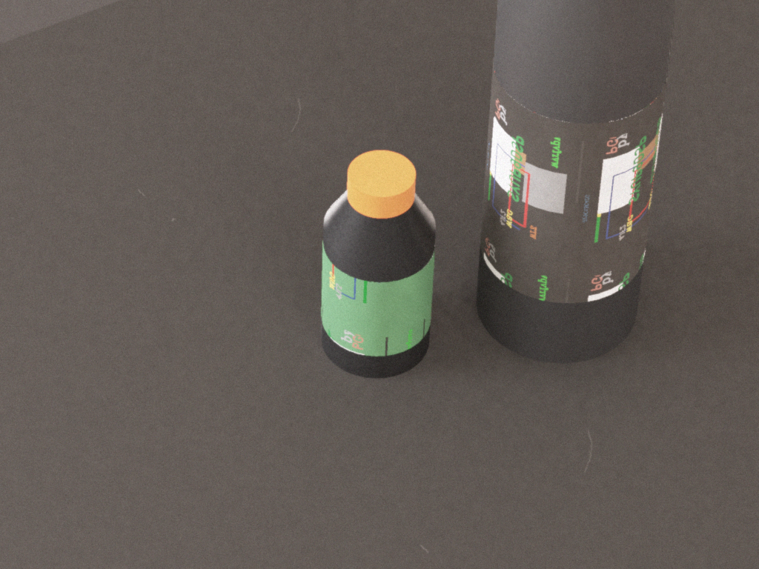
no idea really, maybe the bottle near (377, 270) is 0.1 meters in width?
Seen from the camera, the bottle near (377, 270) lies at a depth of 1.34 meters.
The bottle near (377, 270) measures 0.05 meters across.
